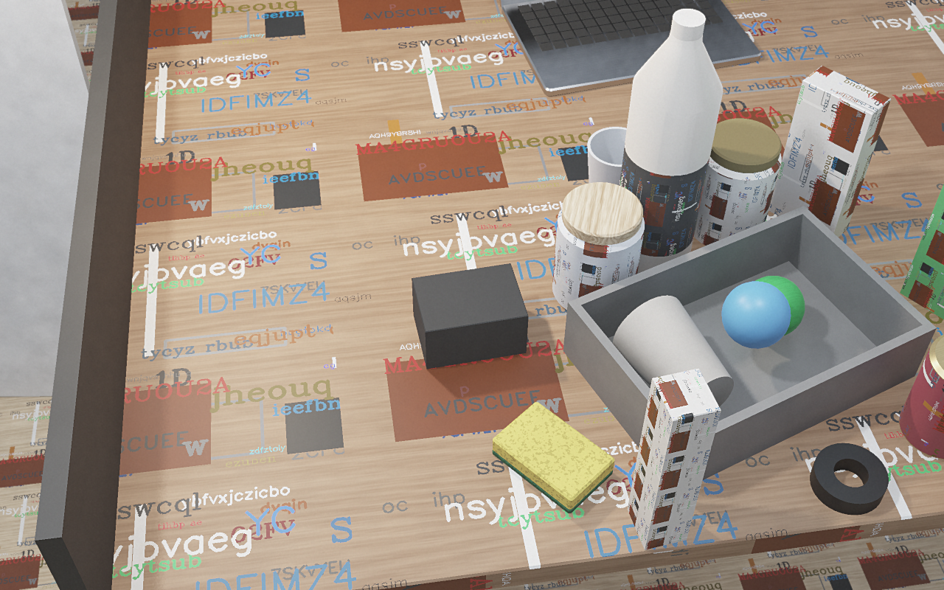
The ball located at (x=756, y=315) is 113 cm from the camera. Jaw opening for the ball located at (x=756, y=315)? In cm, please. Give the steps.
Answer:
Depth = 113.0 cm (given)
Endpoints: (722, 315), (790, 315)
Span in pixels = 790 - 722 = 68 px
Focal length ≈ 1160 px
Real span = depth × span in pixels / focal length = 113.0 × 68 / 1160 = 6.6 cm
